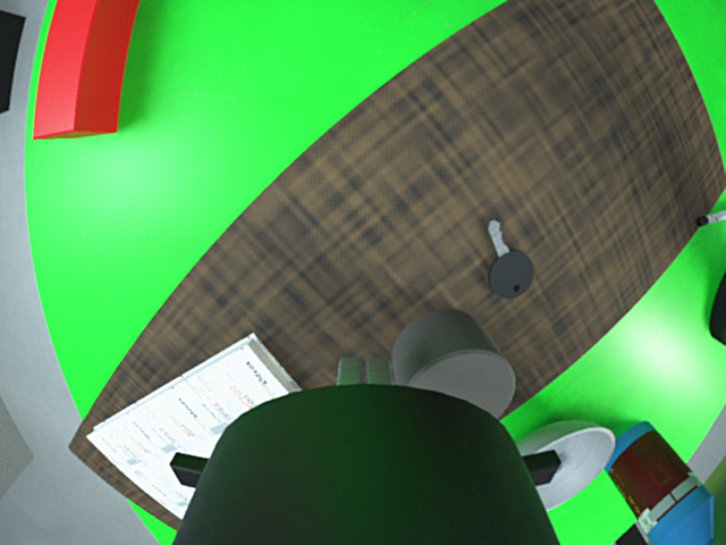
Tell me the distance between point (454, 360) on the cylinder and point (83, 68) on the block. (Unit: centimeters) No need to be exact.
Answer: 21 cm
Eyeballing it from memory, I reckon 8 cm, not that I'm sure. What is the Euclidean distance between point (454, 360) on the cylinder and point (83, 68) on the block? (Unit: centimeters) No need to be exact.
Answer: 21 cm
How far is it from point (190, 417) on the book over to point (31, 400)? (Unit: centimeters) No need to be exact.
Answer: 204 cm
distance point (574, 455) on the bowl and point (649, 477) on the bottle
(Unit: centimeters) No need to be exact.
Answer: 8 cm
